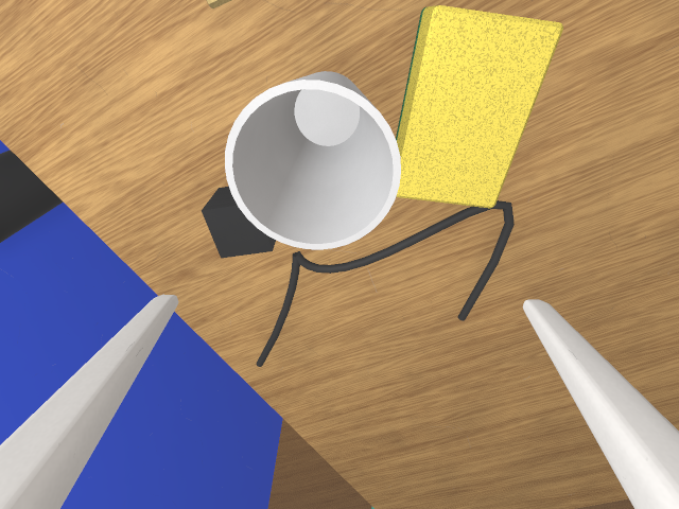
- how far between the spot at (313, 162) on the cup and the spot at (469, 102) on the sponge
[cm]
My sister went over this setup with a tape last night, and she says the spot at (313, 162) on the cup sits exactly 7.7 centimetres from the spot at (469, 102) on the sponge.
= 7.7
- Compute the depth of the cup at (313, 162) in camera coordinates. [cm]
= 18.4
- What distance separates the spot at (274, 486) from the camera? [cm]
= 173.2
